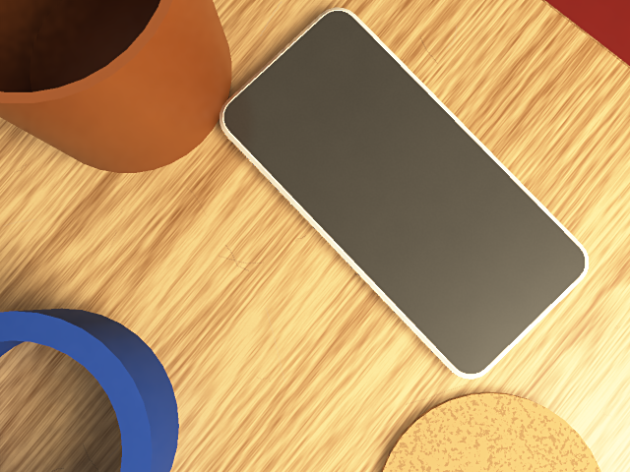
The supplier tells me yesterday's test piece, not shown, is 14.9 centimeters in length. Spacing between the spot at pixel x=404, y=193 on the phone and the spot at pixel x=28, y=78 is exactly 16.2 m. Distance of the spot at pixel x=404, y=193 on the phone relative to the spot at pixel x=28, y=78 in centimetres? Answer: 16.2 m can't be right. It looks like about 16.2 centimeters.
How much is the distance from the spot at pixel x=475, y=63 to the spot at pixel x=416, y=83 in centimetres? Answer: Around 2.9 centimeters.
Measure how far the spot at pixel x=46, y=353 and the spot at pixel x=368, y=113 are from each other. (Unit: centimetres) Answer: Around 16.4 centimeters.
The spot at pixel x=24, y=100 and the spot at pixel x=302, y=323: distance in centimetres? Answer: Around 14.6 centimeters.
